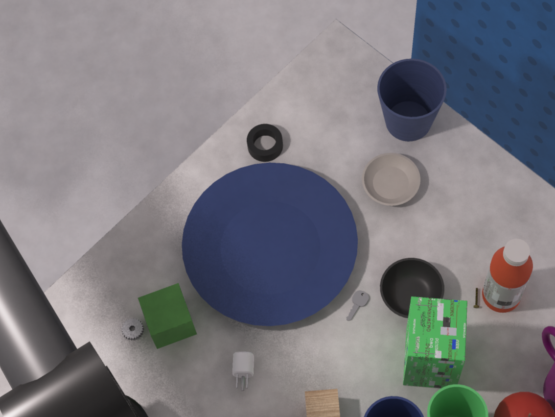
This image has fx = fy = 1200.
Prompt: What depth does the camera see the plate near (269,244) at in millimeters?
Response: 1598

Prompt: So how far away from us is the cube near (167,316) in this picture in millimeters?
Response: 1510

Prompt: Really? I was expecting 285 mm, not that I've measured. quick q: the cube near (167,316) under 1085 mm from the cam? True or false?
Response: false

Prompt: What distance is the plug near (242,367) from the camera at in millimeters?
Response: 1508

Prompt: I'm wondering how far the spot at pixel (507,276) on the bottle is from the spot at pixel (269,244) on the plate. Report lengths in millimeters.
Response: 328

